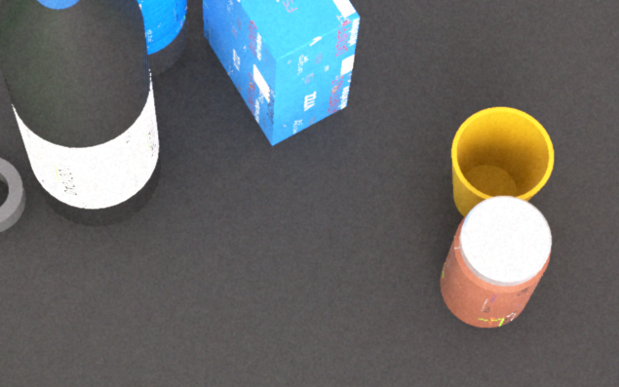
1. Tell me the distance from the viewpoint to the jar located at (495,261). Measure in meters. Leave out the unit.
1.15
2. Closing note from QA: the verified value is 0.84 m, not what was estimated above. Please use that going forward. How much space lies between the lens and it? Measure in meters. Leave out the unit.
0.84
